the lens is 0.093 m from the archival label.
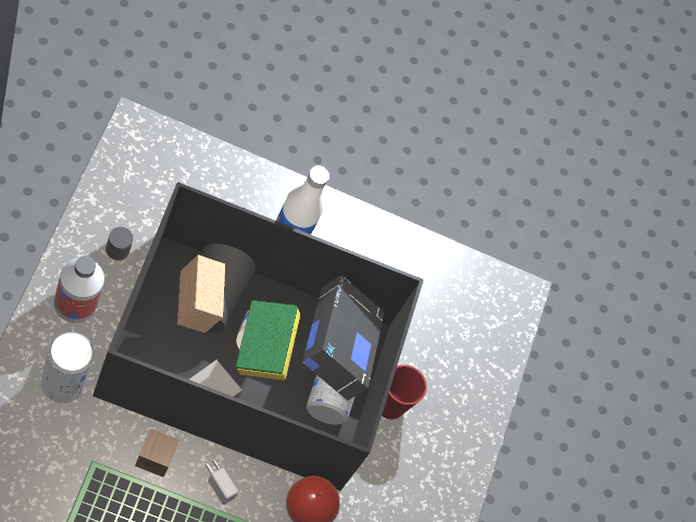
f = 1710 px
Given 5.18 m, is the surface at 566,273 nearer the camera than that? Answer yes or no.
yes
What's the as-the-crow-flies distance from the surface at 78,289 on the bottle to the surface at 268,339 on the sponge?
about 0.29 m
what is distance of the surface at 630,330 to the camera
about 3.71 m
